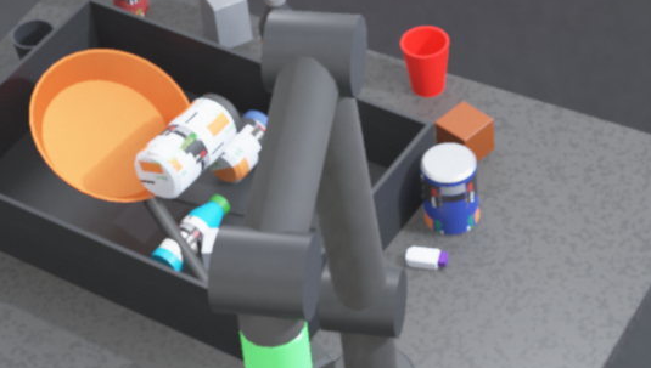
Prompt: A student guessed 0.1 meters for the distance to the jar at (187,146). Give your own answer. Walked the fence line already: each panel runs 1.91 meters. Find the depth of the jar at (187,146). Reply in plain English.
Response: Close to 2.79 meters.

